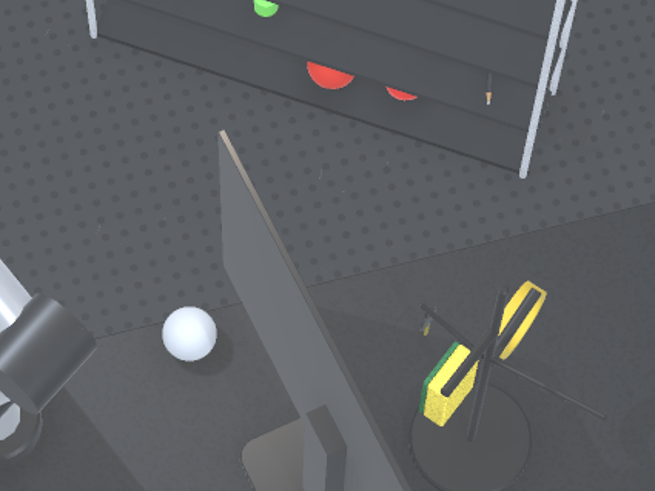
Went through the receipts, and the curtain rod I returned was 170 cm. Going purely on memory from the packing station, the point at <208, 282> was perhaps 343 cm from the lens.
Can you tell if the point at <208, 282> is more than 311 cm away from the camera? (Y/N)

Y

